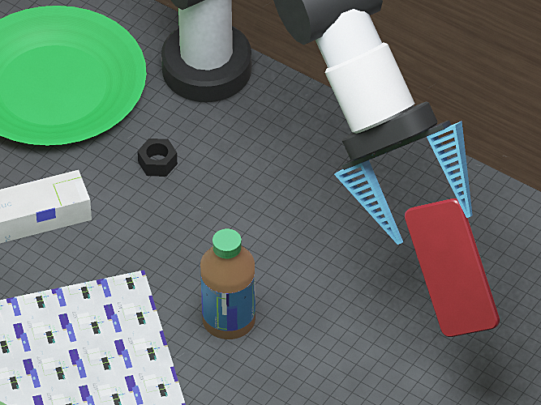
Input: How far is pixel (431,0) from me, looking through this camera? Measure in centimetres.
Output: 472 cm
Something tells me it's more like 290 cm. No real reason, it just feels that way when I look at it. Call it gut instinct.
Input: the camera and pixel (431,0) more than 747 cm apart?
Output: no
